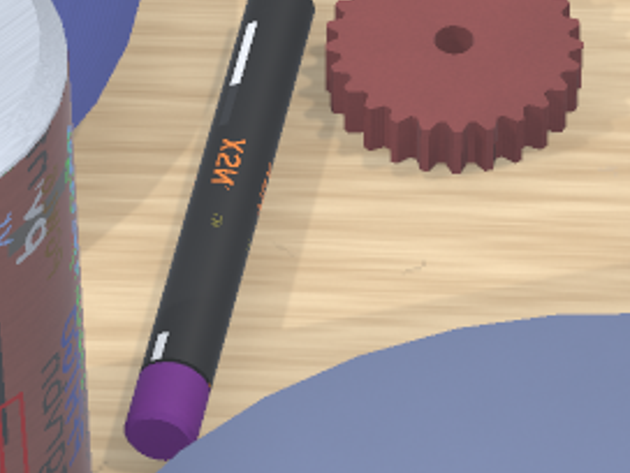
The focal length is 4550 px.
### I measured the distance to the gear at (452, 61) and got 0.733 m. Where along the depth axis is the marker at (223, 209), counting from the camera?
around 0.709 m

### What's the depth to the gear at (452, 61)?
0.733 m

